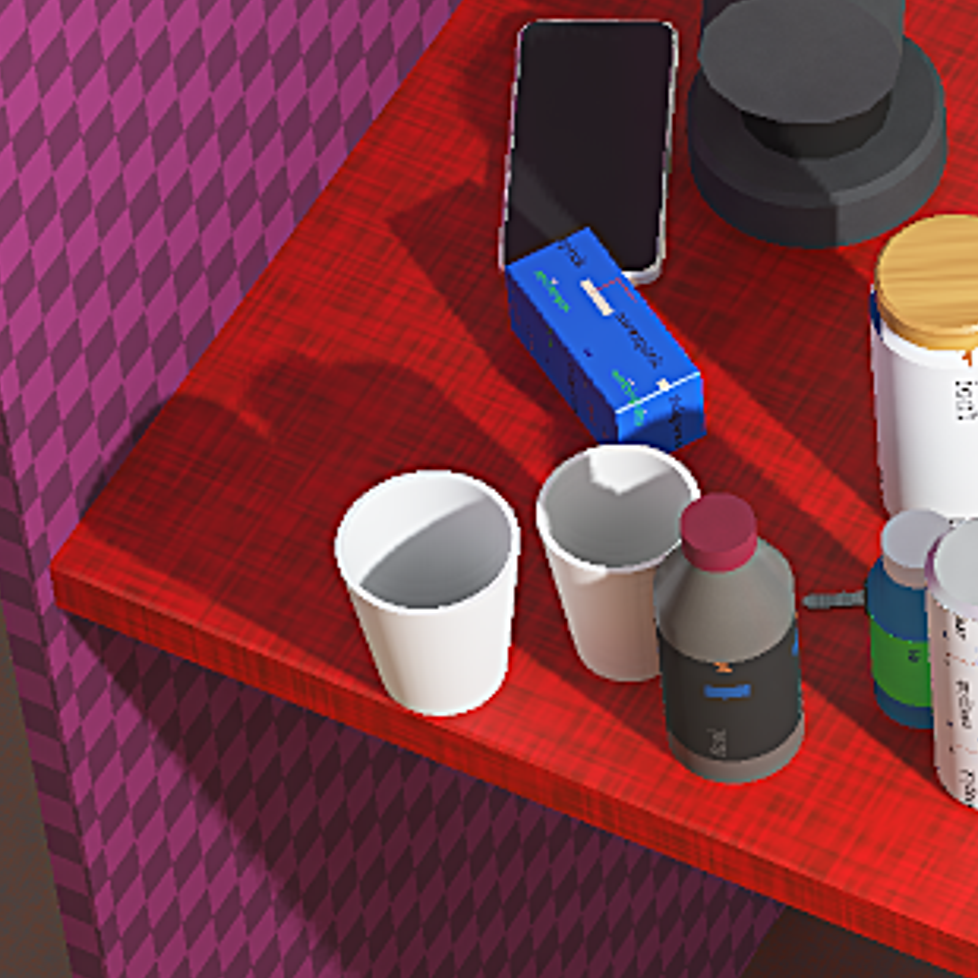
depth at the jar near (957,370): 371cm
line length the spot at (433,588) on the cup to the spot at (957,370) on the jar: 24cm
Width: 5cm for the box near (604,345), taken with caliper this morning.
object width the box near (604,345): 5cm
